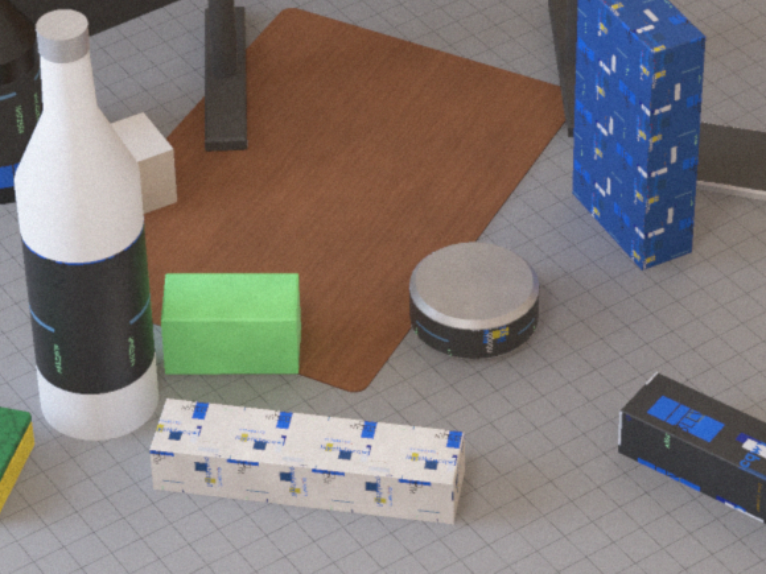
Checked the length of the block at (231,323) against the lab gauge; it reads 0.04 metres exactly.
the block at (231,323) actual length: 0.04 metres
